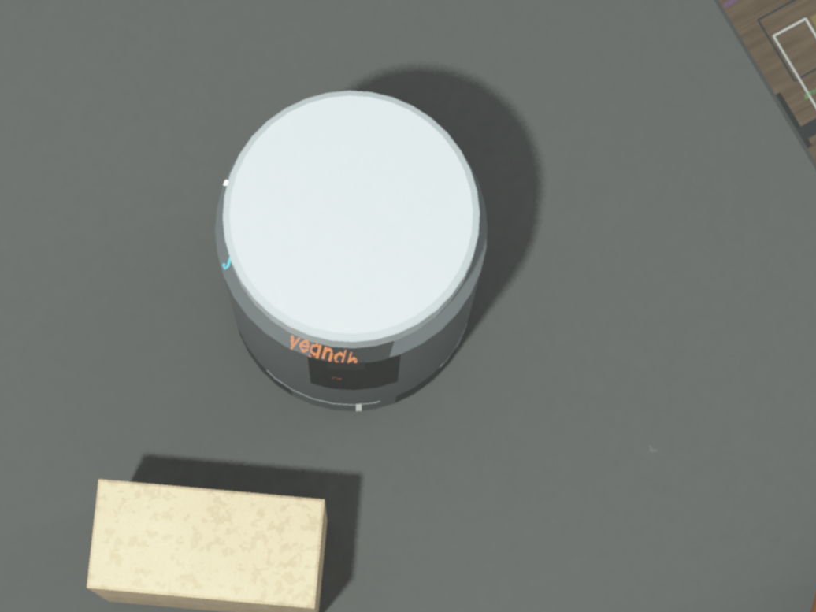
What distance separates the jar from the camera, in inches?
27.3
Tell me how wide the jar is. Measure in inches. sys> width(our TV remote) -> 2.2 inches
3
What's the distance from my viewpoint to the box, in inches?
29
